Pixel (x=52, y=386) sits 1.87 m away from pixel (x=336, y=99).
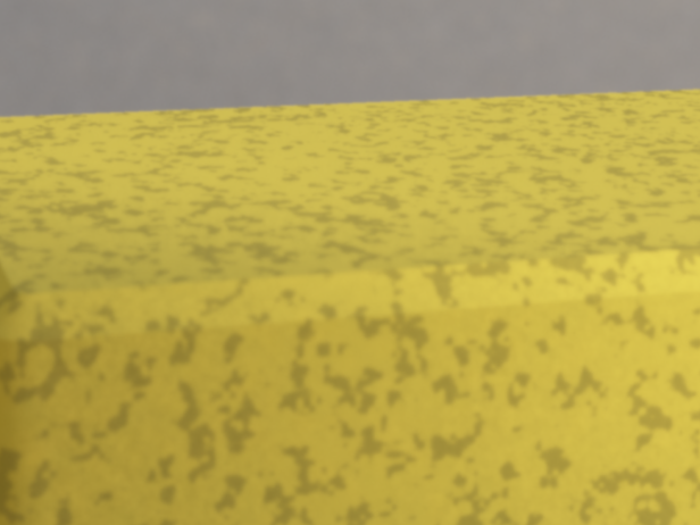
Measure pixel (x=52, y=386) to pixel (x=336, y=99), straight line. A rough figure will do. 1.87 m.
